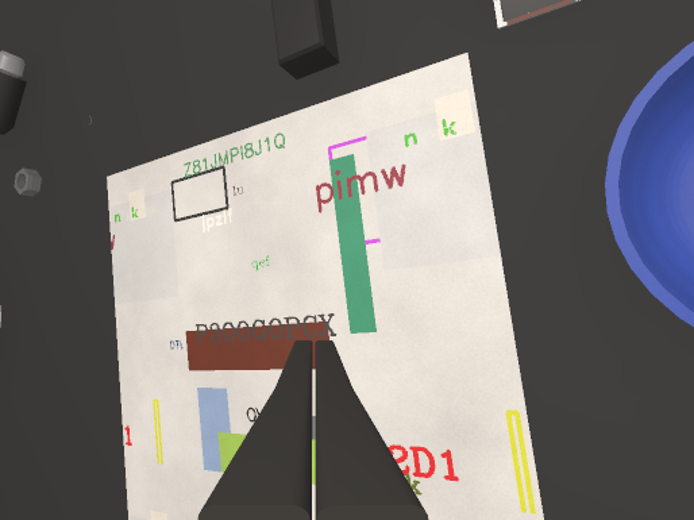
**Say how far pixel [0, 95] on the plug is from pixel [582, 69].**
approx. 34 centimetres

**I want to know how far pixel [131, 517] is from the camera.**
approx. 21.8 centimetres

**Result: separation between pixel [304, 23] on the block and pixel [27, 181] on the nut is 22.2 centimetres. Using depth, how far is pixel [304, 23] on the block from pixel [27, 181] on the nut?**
22.2 centimetres

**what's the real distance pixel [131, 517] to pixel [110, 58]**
approx. 27.1 centimetres

